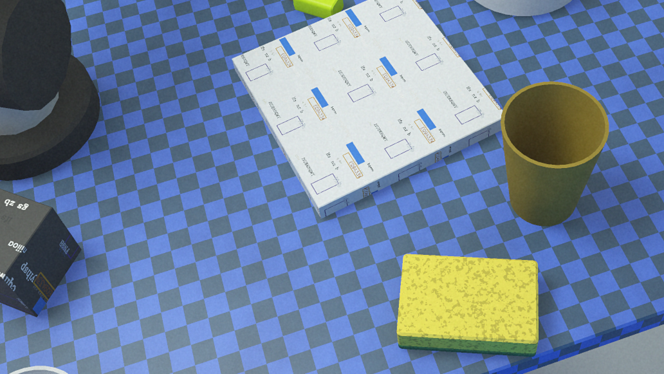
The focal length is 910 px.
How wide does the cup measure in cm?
Approx. 8 cm

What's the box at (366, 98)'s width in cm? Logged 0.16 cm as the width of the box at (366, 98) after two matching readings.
It looks closer to 19.6 cm, so I'd double-check that 0.16 cm.

